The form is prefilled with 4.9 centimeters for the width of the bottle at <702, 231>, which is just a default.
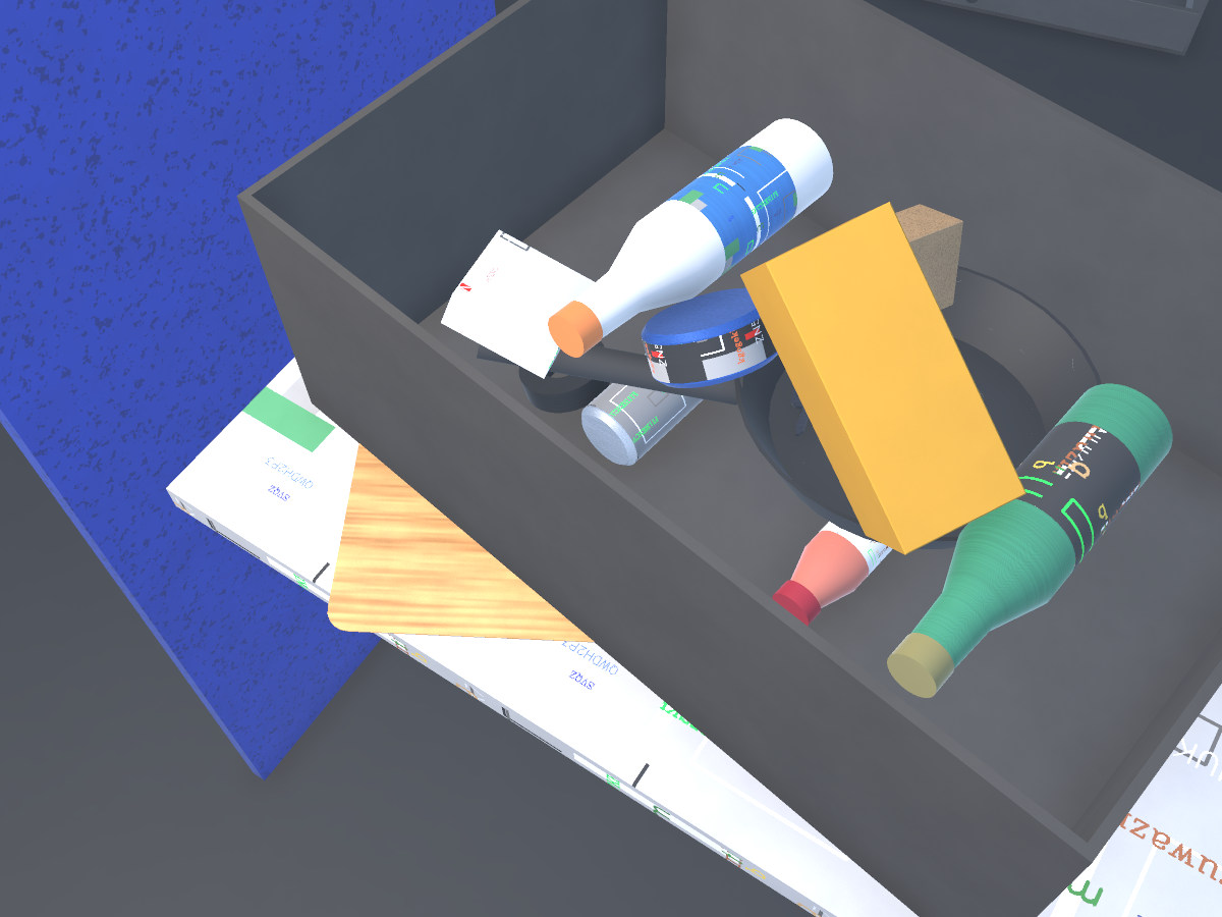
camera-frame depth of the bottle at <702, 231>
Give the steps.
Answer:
Actual size ≈ 5.8 cm
Opposite edges: (661, 205), (716, 279)
Apparent size = √((716 − 661)² + (279 − 205)²) = 92 px
Focal length ≈ 1320 px
Depth = focal length × actual size ÷ apparent size = 1320 × 5.8 ÷ 92 = 83.2 cm
